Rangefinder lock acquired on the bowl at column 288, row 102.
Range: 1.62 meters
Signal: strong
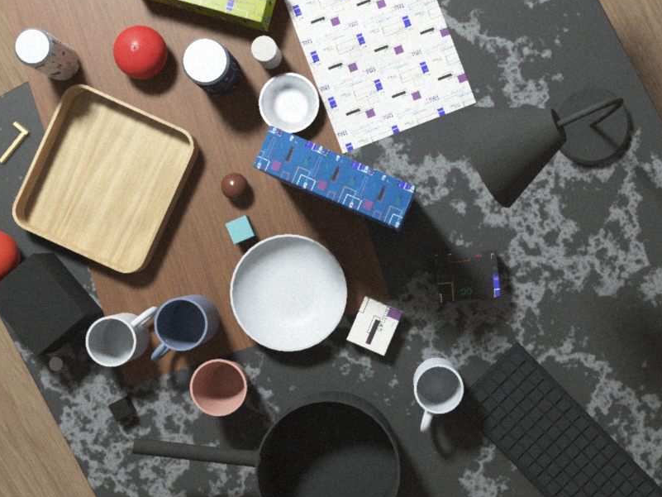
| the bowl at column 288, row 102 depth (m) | 1.62 |
